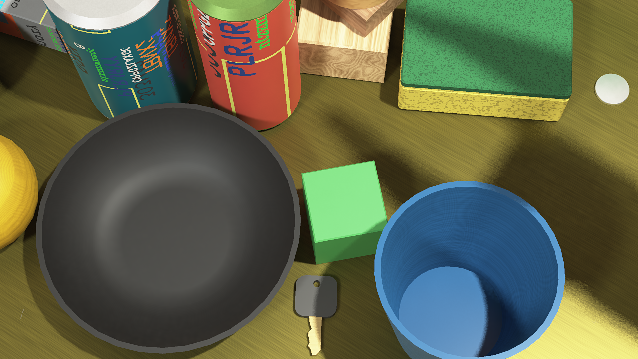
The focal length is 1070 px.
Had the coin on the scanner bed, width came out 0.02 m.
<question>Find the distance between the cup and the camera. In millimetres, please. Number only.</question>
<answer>592</answer>
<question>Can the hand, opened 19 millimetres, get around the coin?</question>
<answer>nope</answer>
